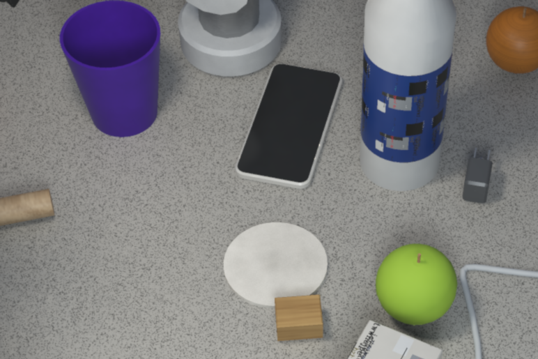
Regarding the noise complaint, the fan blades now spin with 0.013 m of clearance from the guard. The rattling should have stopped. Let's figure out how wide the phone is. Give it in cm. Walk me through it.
Depth ≈ 121.0 cm
Opposite edges: (254, 114), (325, 137)
Apparent size = √((325 − 254)² + (137 − 114)²) = 75 px
Focal length ≈ 1270 px
Physical size = depth × apparent size / focal length = 121.0 × 75 / 1270 = 7.1 cm
